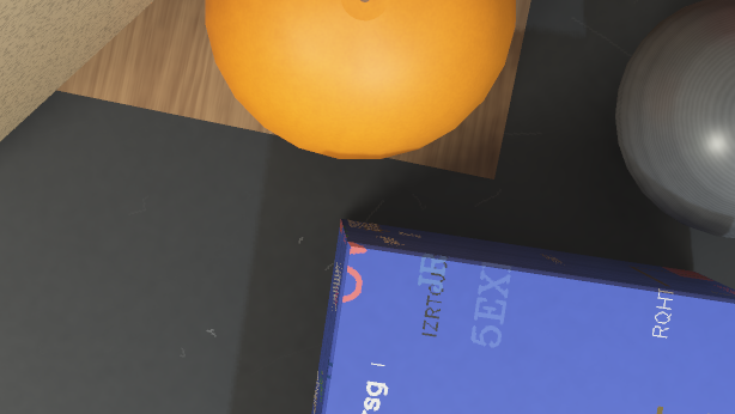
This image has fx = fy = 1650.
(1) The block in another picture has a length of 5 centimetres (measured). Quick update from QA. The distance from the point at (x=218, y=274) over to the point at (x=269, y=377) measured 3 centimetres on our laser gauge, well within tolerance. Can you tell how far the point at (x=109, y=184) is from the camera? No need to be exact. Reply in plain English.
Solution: The depth is 43 centimetres.
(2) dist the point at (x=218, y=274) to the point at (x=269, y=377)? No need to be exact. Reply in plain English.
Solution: It comes to 3 centimetres.
